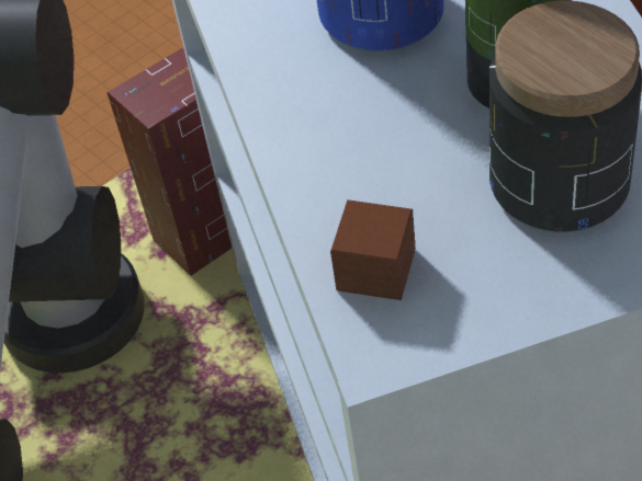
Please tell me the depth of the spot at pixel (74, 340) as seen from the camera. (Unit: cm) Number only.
122.8

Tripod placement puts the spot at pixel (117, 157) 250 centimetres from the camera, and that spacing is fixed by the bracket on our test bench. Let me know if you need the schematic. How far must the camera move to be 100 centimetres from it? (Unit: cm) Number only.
150

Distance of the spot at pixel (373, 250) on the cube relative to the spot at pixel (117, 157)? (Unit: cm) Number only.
180.9

